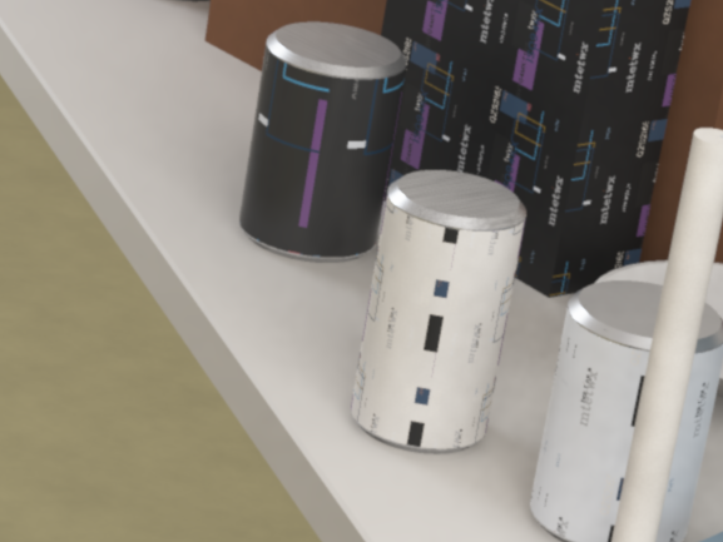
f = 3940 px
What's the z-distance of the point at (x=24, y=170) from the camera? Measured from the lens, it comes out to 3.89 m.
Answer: 3.89 m
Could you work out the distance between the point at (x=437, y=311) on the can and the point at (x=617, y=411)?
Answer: roughly 0.1 m
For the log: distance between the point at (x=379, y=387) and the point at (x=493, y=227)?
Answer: roughly 0.08 m
